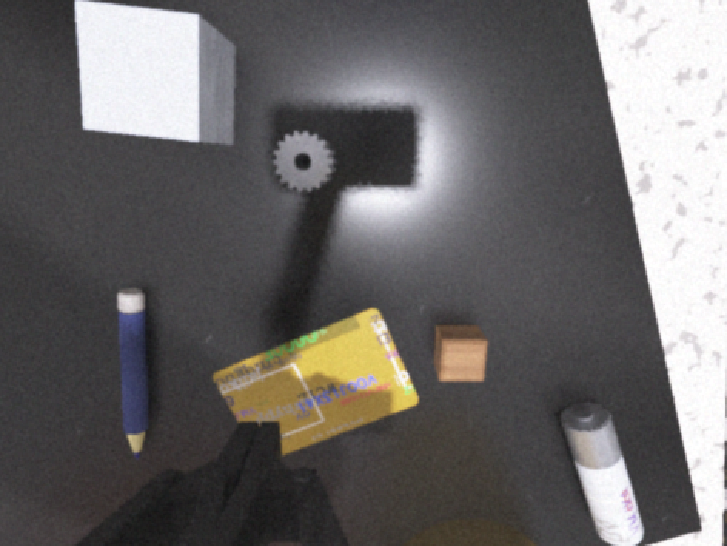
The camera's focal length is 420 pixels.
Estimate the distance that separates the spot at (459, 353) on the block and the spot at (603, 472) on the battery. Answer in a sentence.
Measured point to point, the spot at (459, 353) on the block and the spot at (603, 472) on the battery are 9 cm apart.
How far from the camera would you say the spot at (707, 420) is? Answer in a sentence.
The z-distance from the camera to the spot at (707, 420) is 20.4 cm.
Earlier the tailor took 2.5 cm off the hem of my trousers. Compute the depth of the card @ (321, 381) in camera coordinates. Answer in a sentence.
The distance from the camera to the card @ (321, 381) is 19.9 cm.
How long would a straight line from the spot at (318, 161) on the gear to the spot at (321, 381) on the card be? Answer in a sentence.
The segment joining the spot at (318, 161) on the gear and the spot at (321, 381) on the card has a length of 10.4 cm.
